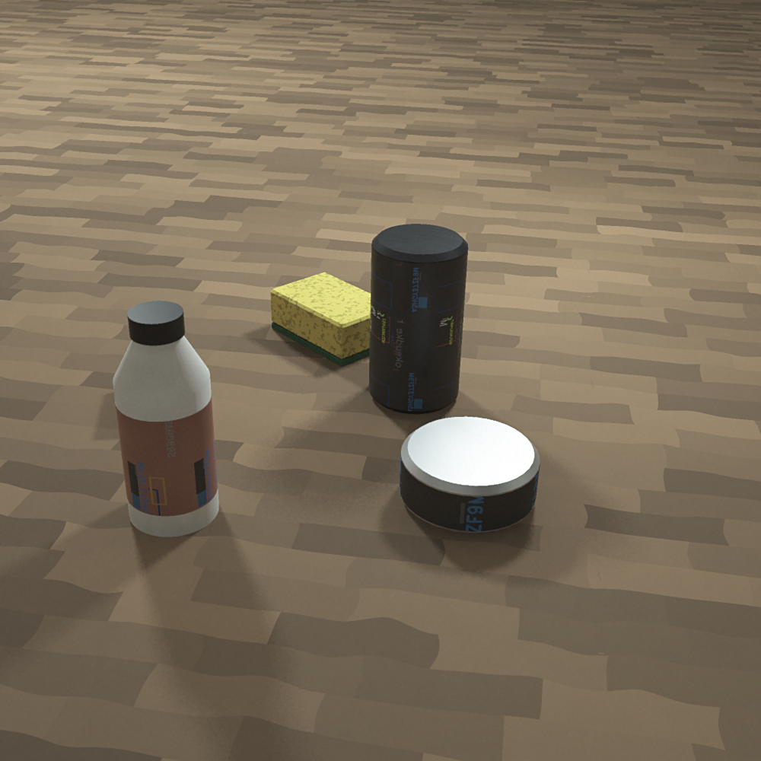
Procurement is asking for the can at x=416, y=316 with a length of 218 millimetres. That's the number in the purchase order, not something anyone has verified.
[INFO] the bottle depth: 549 millimetres
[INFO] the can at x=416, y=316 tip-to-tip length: 133 millimetres
